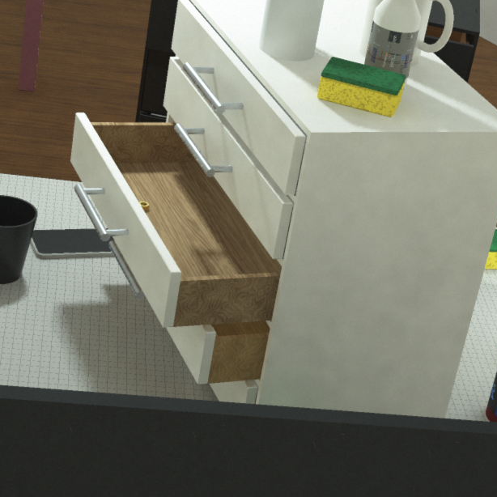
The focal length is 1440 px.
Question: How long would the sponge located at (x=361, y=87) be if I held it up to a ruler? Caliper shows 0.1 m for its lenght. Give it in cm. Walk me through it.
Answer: Real size: about 10.0 cm (your figure)
Answer: 10.0 cm
